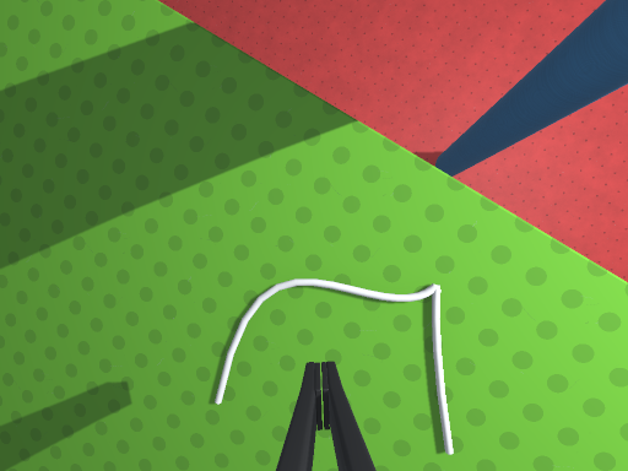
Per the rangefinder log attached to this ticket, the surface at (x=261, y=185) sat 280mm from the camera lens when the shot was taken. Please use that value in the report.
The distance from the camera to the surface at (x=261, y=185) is 280mm.
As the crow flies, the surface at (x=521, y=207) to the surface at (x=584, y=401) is 968mm.
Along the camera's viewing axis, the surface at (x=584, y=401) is 241mm out.
